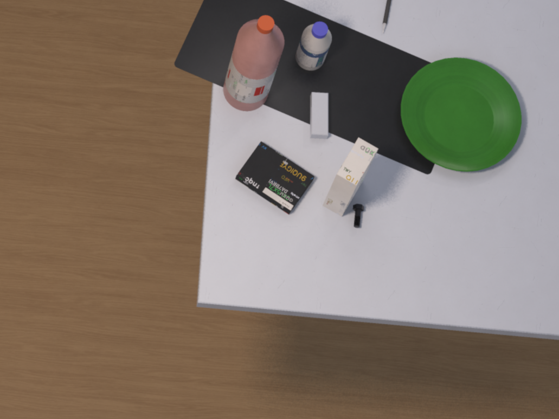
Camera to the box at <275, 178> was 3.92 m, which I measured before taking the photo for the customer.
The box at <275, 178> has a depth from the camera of 3.92 m.
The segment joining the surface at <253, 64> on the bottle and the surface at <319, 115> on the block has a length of 0.25 m.
